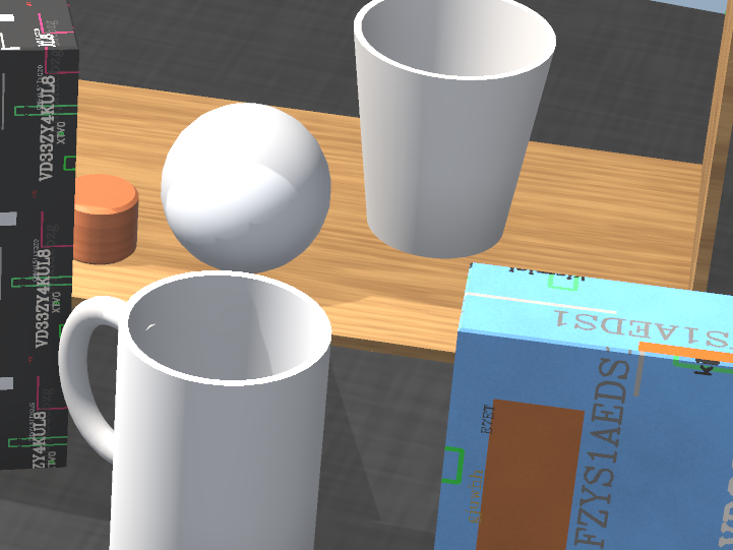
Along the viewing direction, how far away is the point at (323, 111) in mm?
1338 mm
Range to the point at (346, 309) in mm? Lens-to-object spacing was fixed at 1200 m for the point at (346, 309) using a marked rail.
It looks closer to 1191 mm, so I'd double-check that 1200 m.
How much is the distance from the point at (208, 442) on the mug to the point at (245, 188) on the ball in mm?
195 mm
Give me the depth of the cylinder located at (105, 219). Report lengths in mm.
1193 mm
